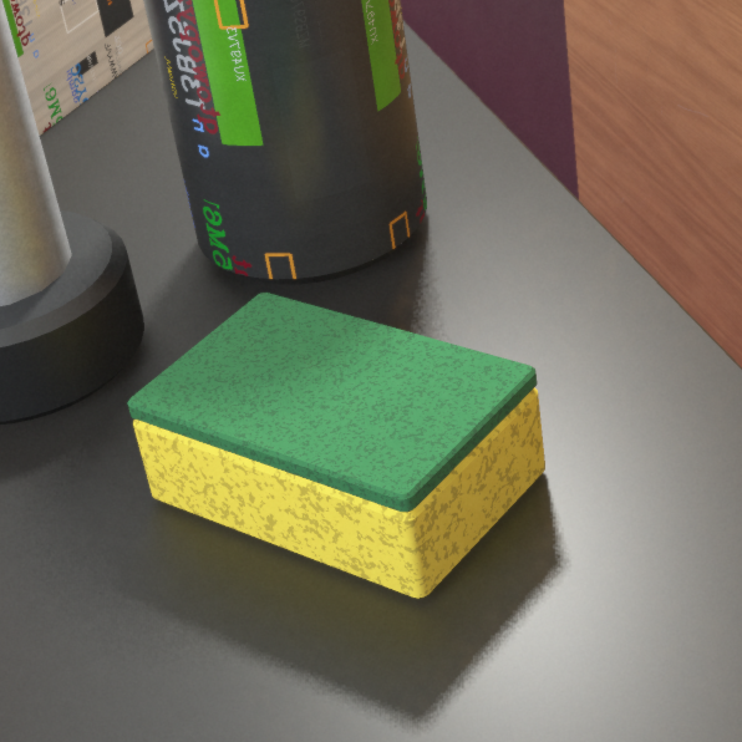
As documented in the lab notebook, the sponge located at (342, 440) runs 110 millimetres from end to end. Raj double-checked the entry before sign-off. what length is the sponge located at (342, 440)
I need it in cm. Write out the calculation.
Real size ≈ 11.0 cm (from the question)
There's nothing to calculate: the length is 11.0 cm.
